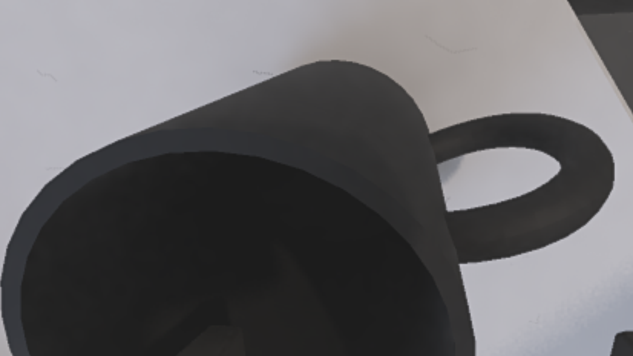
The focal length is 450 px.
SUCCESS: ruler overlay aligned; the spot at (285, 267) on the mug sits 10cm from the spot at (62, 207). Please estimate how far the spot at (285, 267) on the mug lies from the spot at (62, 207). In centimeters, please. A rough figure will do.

10

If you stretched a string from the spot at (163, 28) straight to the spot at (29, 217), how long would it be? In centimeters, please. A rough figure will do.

12

